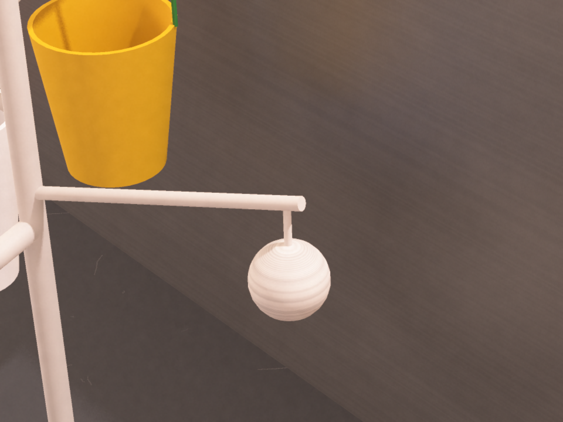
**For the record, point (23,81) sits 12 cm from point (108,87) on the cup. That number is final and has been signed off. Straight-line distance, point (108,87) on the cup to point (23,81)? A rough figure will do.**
It comes to 12 cm.

